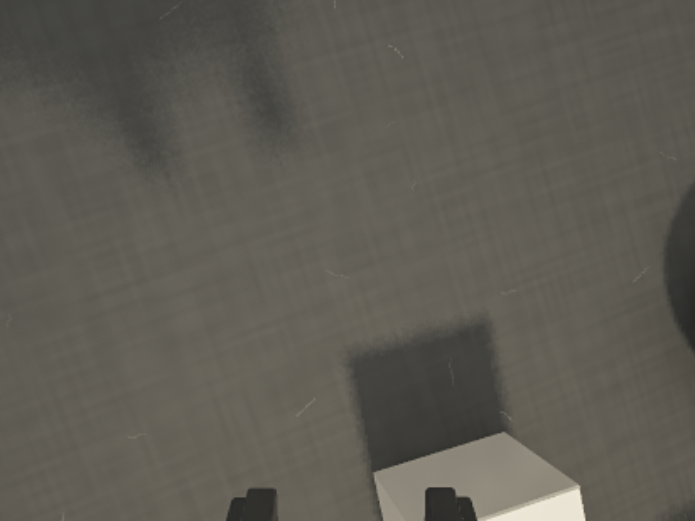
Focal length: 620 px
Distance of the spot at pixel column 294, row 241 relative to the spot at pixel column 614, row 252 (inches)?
5.3 inches.
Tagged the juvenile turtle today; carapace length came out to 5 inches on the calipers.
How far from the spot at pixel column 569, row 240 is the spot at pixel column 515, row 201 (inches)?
1.1 inches.
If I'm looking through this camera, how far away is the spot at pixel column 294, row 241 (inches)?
9 inches.
